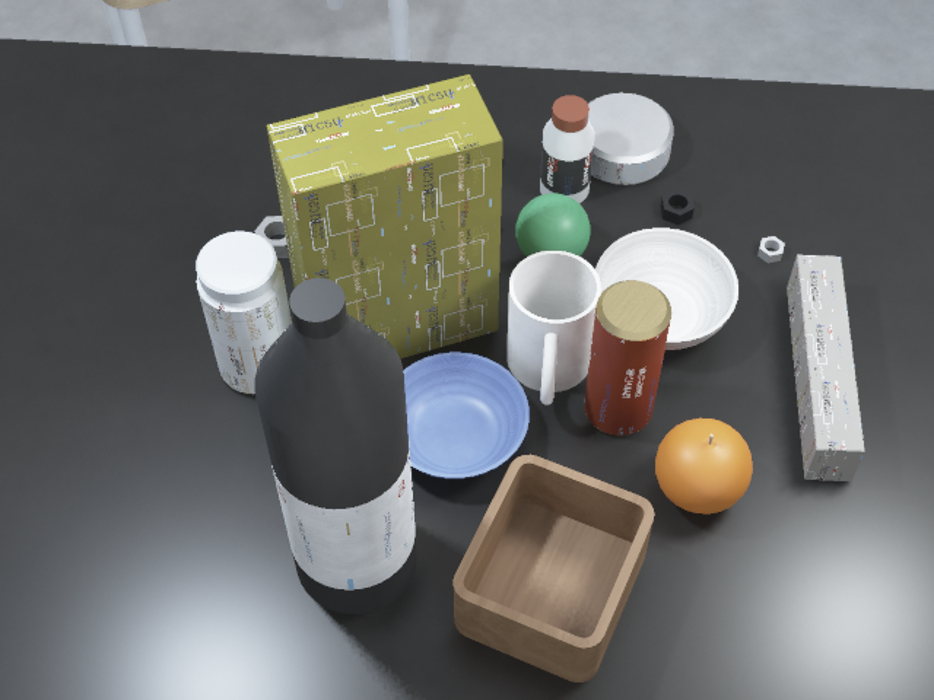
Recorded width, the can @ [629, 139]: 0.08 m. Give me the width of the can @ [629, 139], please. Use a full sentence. Measured across, the can @ [629, 139] comes to 0.08 m.
